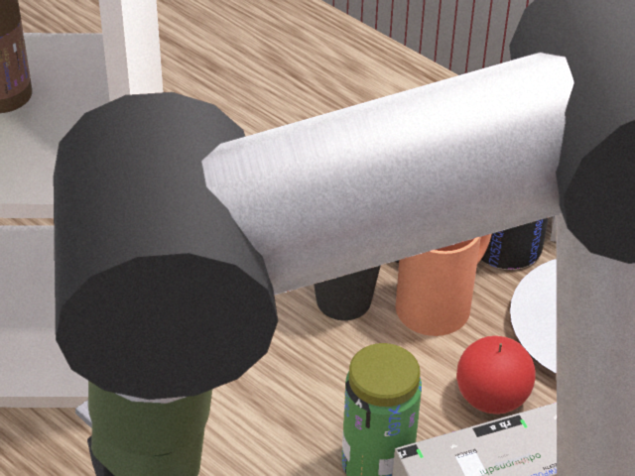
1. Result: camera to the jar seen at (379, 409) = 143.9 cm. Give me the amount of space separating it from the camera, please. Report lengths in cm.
143.9
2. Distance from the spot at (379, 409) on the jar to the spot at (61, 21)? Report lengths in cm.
92.2
